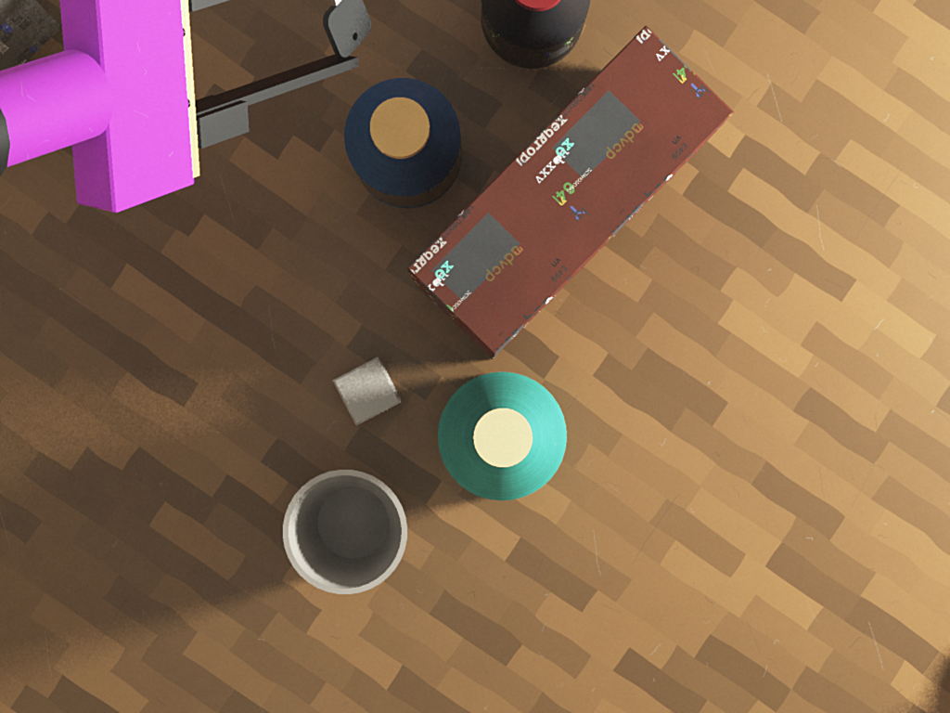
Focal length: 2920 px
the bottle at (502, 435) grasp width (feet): 0.2
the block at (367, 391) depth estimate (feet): 5.3
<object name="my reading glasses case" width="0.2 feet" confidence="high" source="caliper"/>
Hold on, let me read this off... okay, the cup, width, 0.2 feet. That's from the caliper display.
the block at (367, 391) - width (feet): 0.1
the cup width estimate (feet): 0.2
